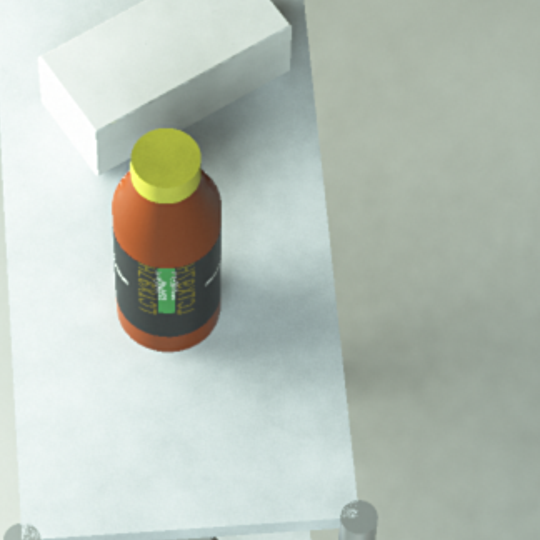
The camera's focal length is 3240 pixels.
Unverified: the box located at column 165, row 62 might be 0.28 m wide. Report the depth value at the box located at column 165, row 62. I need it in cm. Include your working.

Real size ≈ 6.1 cm
Edges: (135, 6), (197, 120)
Size in the image = sqrt((197 - 135)^2 + (120 - 6)^2) = 130 px
Depth = focal length * real size / size in the image = 3240 * 6.1 / 130 = 152.0 cm
